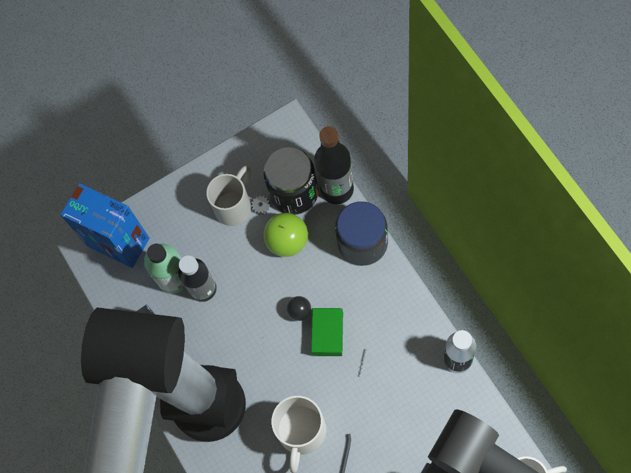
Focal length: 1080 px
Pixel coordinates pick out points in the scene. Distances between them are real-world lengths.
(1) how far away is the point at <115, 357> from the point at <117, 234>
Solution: 0.54 m.
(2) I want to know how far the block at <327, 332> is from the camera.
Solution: 1.82 m.
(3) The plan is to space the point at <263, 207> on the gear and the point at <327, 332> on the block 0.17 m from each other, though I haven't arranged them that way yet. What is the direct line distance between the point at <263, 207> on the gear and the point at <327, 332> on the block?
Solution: 0.26 m.
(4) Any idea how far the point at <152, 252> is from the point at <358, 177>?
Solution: 1.18 m.
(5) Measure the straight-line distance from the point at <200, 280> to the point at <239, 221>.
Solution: 0.17 m.
